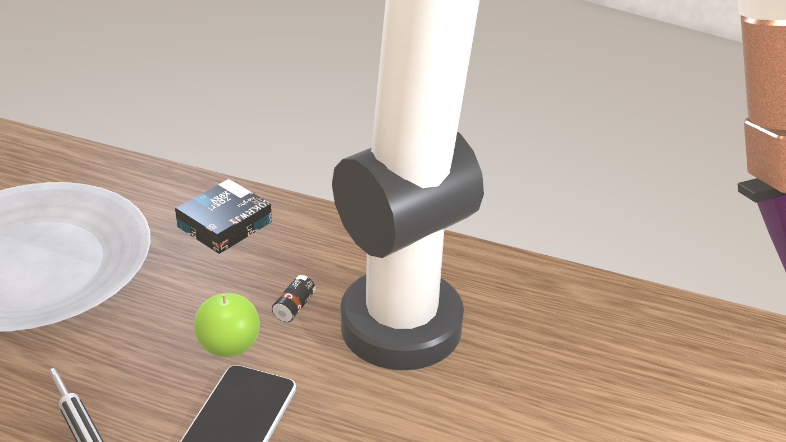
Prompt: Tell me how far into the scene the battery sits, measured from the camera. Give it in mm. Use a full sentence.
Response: Along the camera's viewing axis, the battery is 993 millimeters out.

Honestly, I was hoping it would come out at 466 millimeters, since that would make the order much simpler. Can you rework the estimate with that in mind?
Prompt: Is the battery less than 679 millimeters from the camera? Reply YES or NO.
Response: NO

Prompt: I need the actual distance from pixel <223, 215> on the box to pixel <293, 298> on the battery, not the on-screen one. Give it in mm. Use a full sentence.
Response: From pixel <223, 215> on the box to pixel <293, 298> on the battery it is 163 millimeters.

